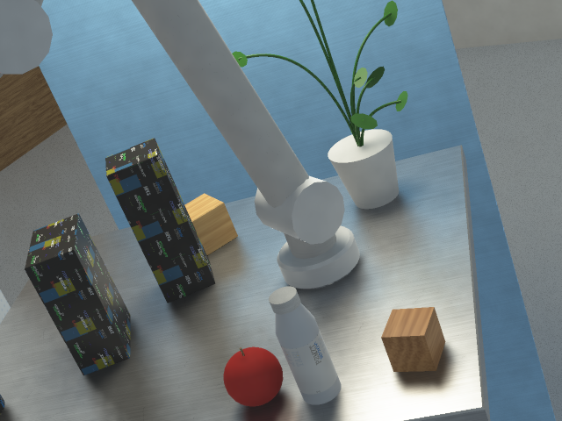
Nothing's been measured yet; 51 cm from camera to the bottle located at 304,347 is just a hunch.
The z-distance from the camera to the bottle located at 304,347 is 94.8 cm.
